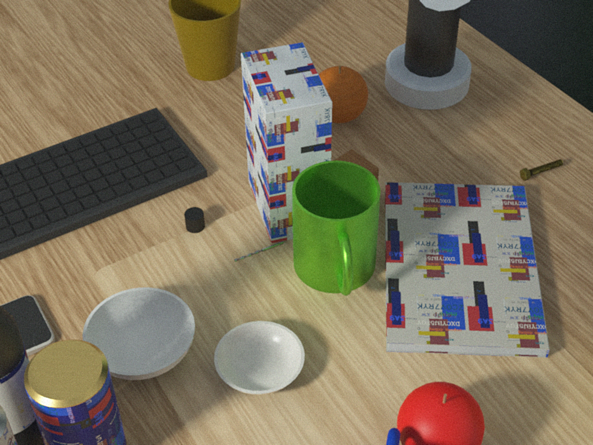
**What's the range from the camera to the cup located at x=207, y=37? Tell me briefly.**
Approximately 119.9 centimetres.

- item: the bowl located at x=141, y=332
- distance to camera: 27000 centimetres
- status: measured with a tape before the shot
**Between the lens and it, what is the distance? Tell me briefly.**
That 27000 centimetres doesn't fit this picture. I'd estimate 97.2 centimetres.

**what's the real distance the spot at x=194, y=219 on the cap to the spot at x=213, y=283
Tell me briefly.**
I'd say 7.7 centimetres.

